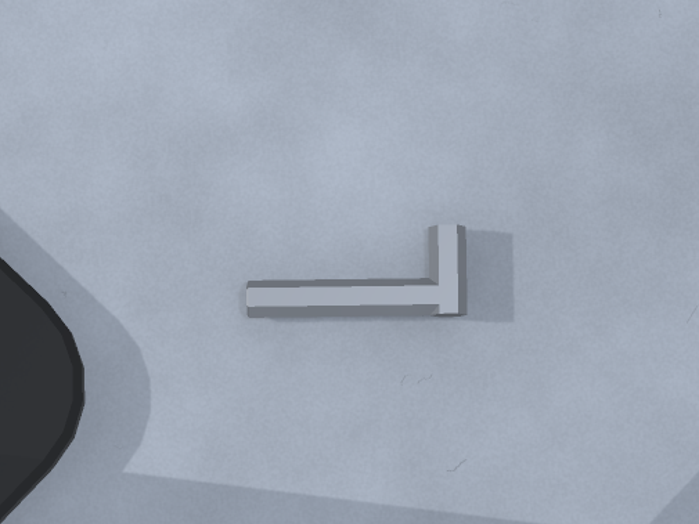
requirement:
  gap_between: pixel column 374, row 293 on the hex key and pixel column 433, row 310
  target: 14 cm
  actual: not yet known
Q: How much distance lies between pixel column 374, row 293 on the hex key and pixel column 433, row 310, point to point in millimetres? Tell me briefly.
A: 14mm
